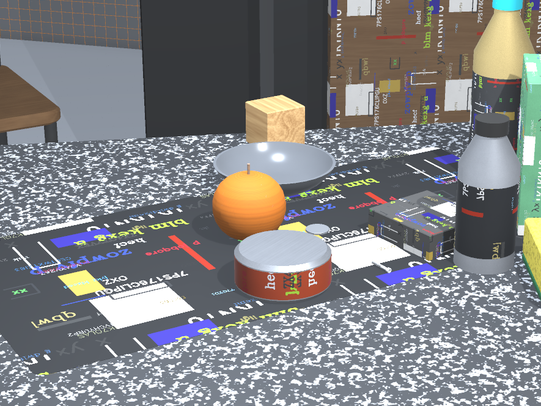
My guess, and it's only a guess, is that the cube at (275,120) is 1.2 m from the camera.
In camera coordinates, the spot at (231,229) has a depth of 1.24 m.
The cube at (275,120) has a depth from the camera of 1.48 m.
